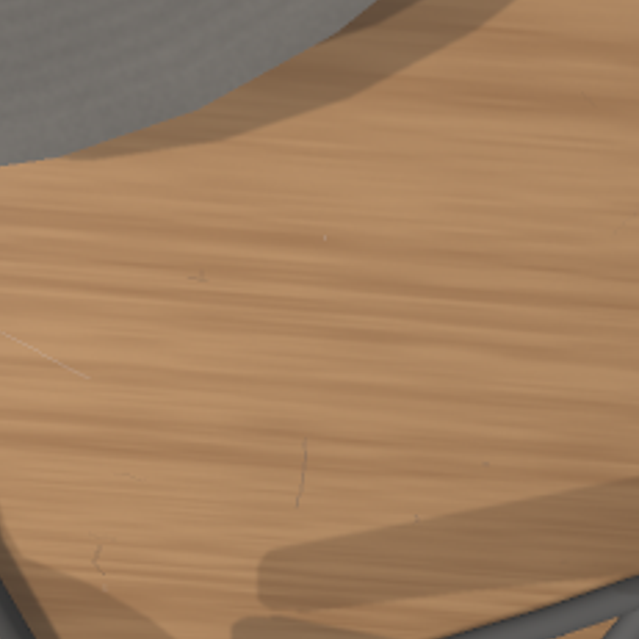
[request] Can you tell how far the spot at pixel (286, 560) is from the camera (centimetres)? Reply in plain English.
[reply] Close to 12.1 cm.
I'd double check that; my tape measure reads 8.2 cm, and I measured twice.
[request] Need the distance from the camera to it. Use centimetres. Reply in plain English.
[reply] 8.2 cm, as you mentioned.
